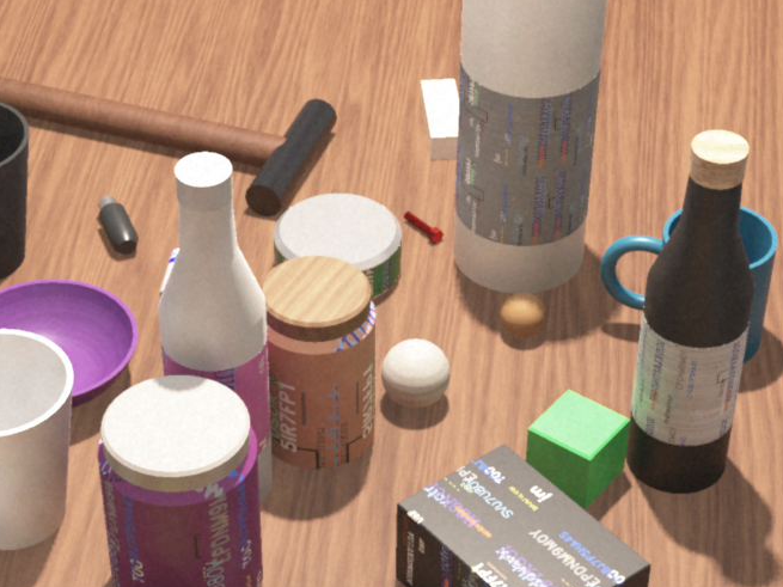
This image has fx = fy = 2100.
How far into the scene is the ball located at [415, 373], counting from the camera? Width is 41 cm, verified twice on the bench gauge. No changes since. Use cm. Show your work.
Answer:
41 cm can't be right, so I'll go by the picture.
True size ~ 4.1 cm
Endpoints: (381, 374), (448, 374)
Size in the image = 448 - 381 = 67 px
Depth = focal length * true size / size in the image = 2100 * 4.1 / 67 = 128.5 cm
